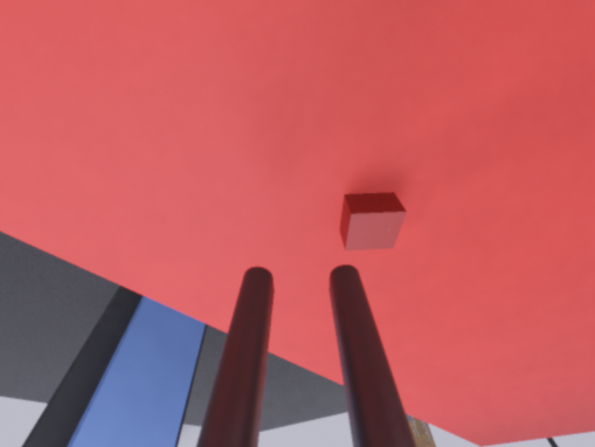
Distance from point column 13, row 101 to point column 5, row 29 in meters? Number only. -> 0.025
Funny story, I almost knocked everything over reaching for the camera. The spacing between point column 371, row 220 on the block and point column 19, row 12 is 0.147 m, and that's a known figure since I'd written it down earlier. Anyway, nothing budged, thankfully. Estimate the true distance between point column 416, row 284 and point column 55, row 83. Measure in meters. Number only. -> 0.231
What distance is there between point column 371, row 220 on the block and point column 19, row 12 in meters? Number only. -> 0.147
